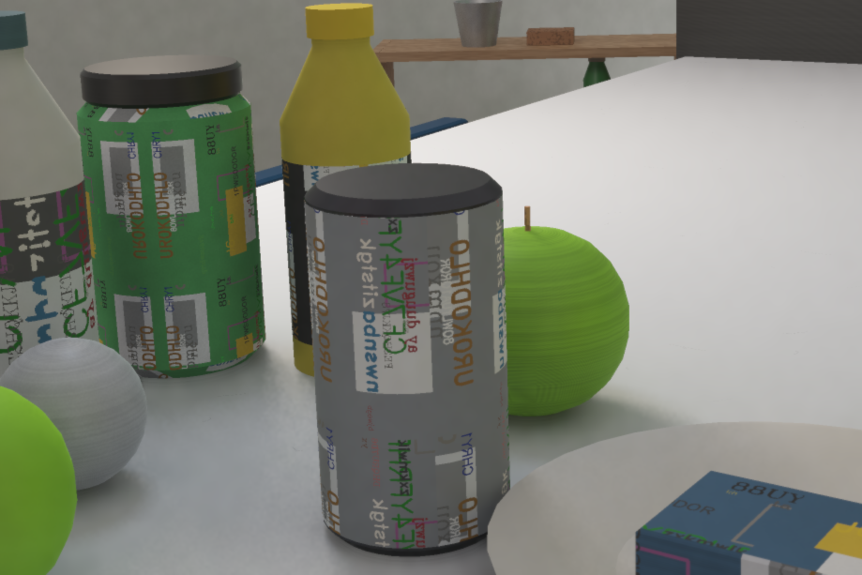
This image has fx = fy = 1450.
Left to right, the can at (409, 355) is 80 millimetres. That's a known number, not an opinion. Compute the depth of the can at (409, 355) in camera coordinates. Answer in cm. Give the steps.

Physical size = 8.0 cm (your figure)
Opposite edges: (314, 364), (506, 355)
Size in the image = sqrt((506 - 314)**2 + (364 - 355)**2) = 192 px
Distance from the camera = focal length * physical size / size in the image = 1450 * 8.0 / 192 = 60.4 cm
